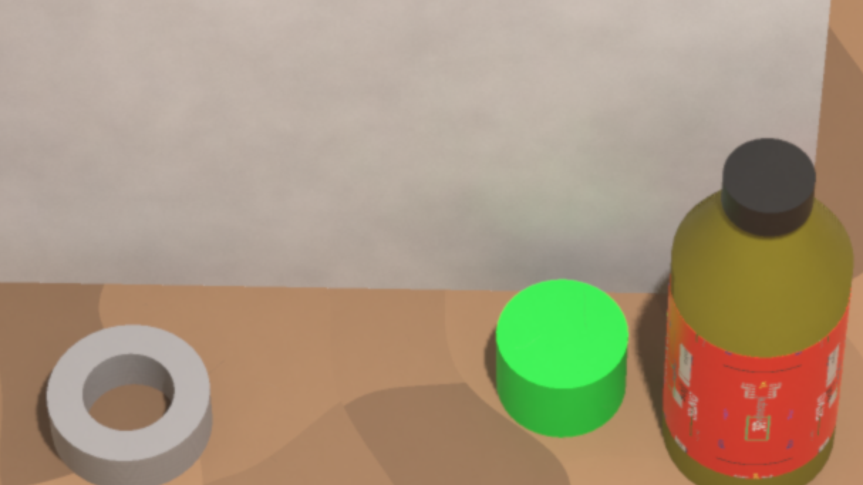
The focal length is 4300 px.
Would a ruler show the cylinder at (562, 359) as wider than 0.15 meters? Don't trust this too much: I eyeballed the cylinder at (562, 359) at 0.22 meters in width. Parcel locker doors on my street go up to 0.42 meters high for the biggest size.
nope
